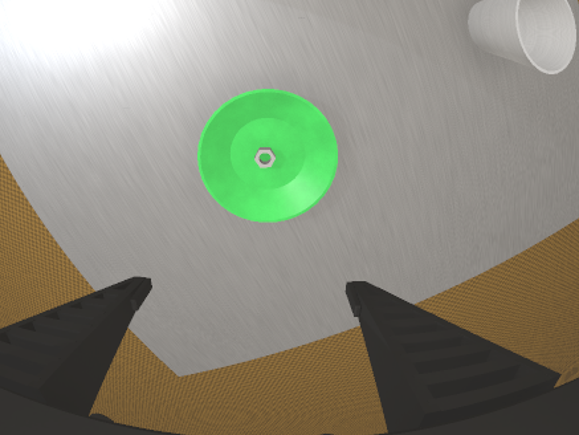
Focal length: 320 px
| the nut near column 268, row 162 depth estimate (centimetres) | 33.3 |
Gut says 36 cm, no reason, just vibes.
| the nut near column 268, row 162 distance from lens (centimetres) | 33.3 |
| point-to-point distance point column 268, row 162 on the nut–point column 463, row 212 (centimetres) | 26.6 |
